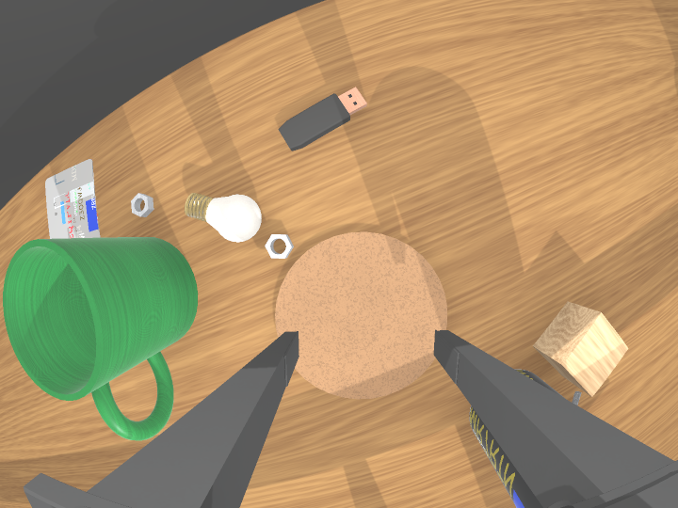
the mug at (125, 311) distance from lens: 12.5 cm
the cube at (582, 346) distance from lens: 15.2 cm
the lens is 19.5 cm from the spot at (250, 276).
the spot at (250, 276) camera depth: 19.5 cm
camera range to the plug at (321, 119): 18 cm
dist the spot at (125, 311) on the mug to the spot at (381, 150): 15.1 cm
